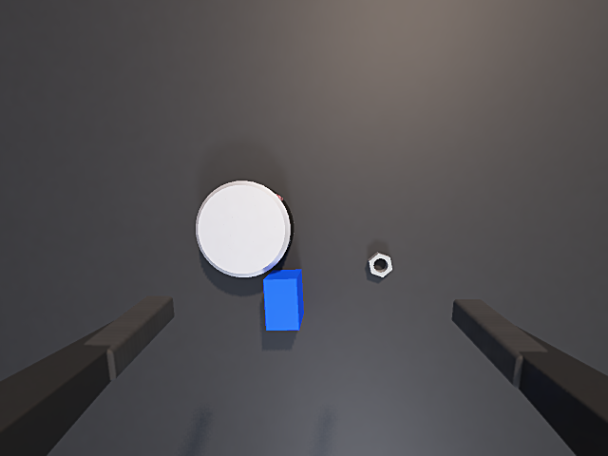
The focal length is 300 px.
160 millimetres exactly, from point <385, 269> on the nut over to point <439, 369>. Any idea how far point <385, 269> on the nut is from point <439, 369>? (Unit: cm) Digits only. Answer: 16
